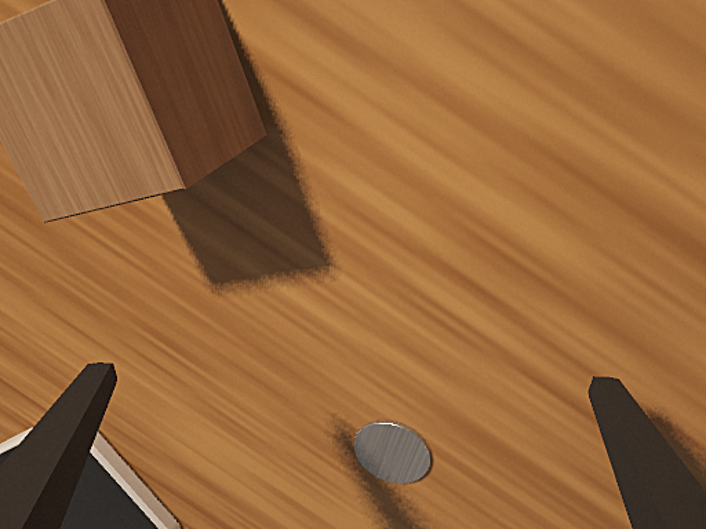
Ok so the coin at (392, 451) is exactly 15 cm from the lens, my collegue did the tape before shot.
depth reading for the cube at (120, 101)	9.3 cm.
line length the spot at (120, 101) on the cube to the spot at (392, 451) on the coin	10 cm.
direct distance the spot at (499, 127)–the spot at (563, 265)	2.9 cm.
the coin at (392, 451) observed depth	15 cm.
